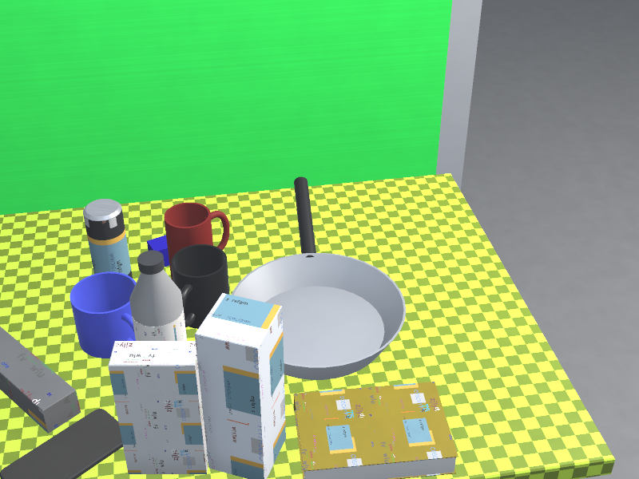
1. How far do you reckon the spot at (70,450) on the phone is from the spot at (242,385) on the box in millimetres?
257 mm
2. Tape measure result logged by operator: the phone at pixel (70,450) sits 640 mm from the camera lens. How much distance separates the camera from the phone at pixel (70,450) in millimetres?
640 mm
